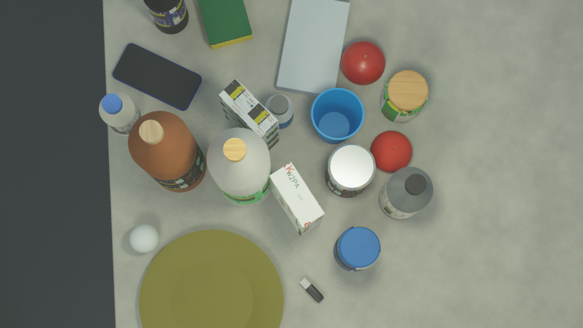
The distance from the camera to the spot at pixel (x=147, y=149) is 1159 mm.
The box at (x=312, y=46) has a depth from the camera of 1439 mm.
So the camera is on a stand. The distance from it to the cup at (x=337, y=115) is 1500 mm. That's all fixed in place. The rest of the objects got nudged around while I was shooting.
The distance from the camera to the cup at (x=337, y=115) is 1500 mm.
